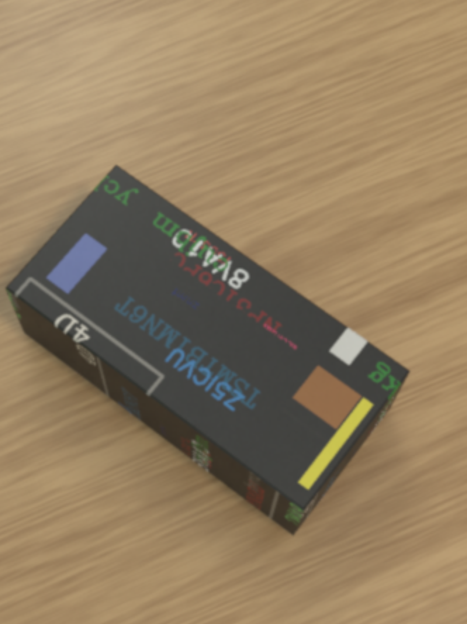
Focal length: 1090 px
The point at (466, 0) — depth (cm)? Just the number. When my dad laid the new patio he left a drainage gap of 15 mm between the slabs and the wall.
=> 51.3
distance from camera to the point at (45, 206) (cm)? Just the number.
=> 46.9
